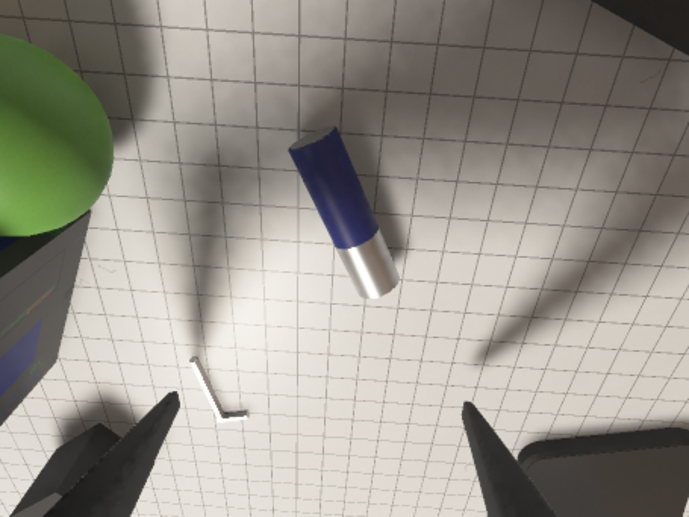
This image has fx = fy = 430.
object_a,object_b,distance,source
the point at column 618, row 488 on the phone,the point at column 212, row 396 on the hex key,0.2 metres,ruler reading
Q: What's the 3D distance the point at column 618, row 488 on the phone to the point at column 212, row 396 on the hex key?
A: According to the information above, 0.2 metres.
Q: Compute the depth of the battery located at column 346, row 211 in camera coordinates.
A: It's 0.135 metres away.
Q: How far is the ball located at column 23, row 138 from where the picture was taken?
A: It's 0.099 metres away.
